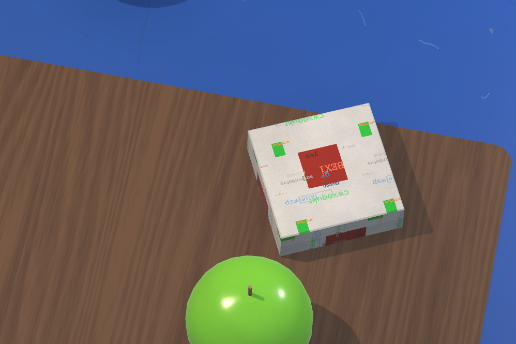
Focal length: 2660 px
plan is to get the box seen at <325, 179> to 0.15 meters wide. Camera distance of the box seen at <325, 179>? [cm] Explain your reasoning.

Real span ≈ 8.4 cm
Edges: (261, 194), (389, 163)
Span in the image = √((389 - 261)² + (194 - 163)²) = 132 px
Distance from the camera = focal length × real span / span in the image = 2660 × 8.4 / 132 = 169.3 cm
